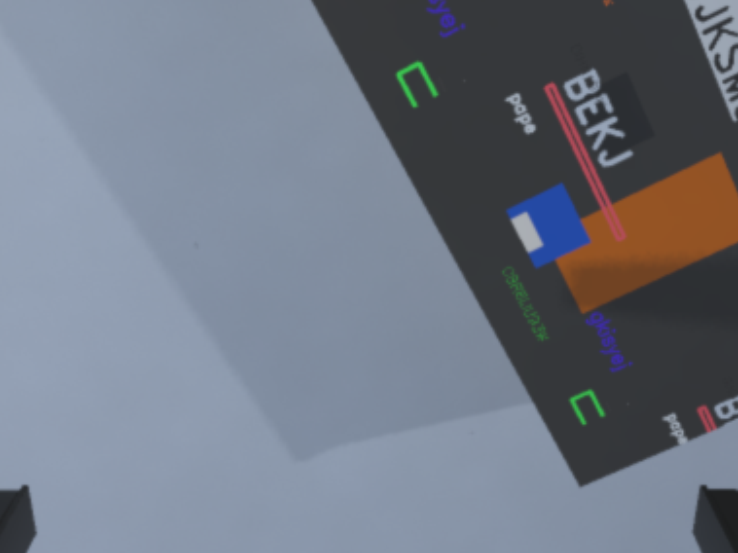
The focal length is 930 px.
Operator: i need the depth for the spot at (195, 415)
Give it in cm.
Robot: 22.5
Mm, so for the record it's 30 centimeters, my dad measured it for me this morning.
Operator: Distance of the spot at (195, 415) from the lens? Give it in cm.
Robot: 30
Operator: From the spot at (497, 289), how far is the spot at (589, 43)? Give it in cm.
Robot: 6.4
